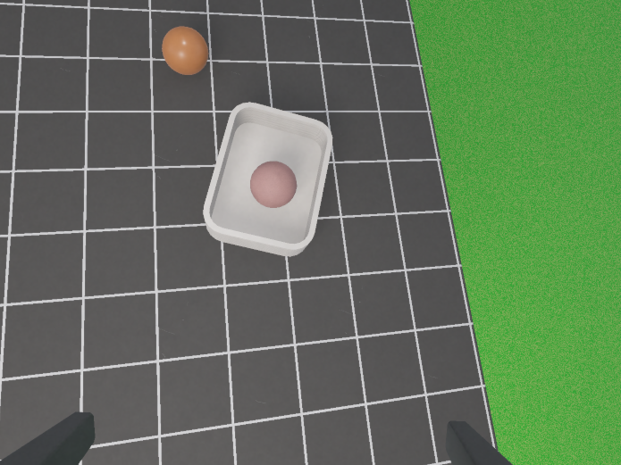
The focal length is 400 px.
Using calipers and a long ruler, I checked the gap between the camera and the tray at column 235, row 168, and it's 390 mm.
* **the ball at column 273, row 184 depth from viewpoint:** 349 mm
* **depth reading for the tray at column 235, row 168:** 390 mm
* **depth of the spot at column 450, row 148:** 1363 mm
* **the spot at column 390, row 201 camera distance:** 415 mm
